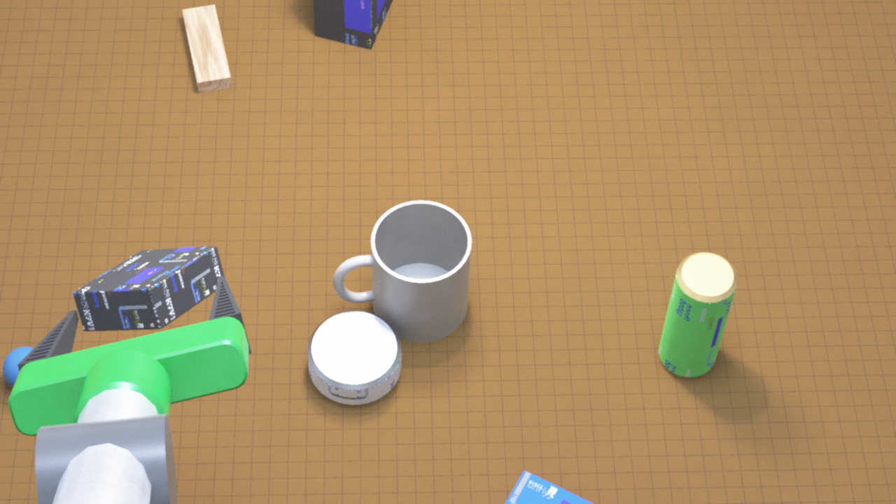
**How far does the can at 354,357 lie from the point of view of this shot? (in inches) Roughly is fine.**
61

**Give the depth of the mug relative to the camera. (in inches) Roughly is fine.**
65

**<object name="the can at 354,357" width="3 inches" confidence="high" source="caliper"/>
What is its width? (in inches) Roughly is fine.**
3

